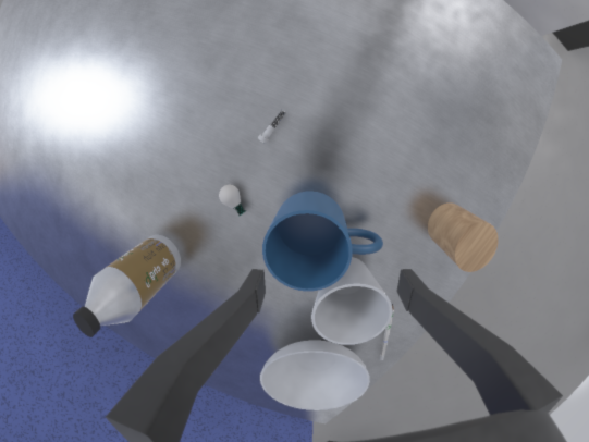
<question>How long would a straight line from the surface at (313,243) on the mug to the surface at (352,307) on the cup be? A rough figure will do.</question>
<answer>10 cm</answer>
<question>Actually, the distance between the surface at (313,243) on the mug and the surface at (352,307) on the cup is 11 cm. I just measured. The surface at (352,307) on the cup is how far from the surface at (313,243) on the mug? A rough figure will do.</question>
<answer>11 cm</answer>
